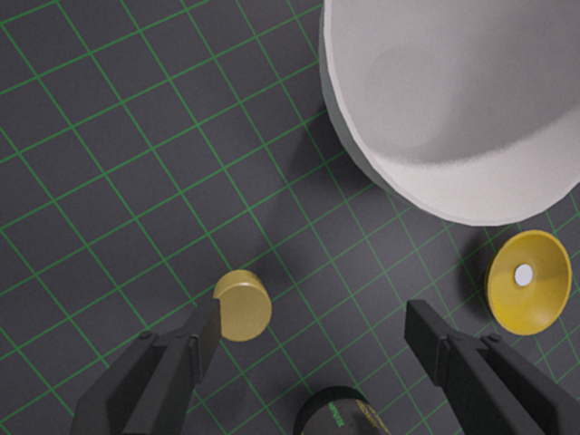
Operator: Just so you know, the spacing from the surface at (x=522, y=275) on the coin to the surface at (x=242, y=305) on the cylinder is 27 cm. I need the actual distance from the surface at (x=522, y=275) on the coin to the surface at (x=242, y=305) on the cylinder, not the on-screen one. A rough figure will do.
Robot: 27 cm
